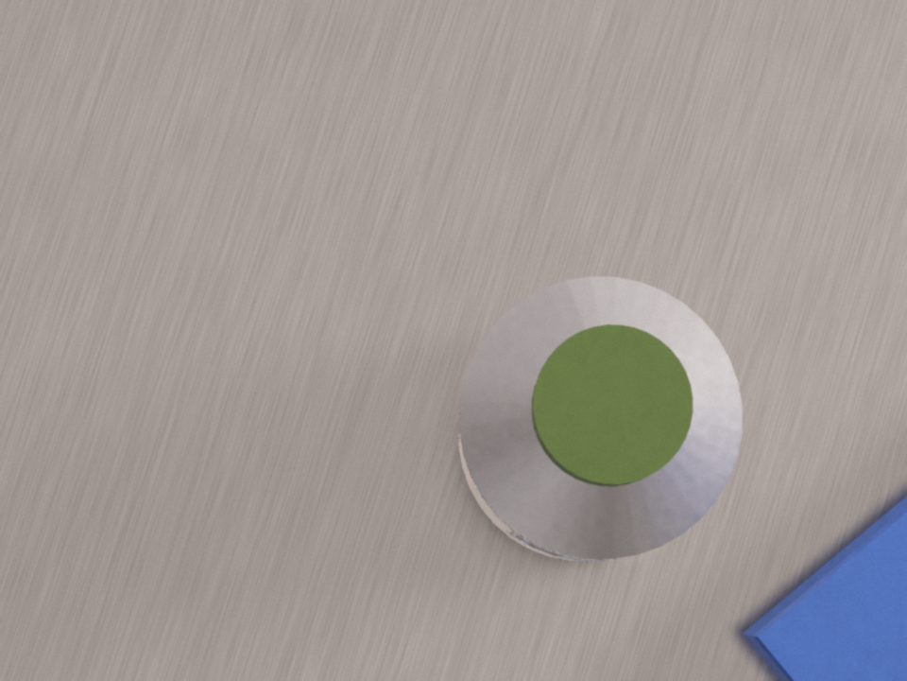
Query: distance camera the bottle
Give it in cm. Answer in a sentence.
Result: The camera is 46.4 cm from the bottle.
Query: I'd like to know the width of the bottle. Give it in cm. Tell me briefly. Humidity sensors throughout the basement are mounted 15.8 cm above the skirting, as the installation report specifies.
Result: 5.7 cm or so.
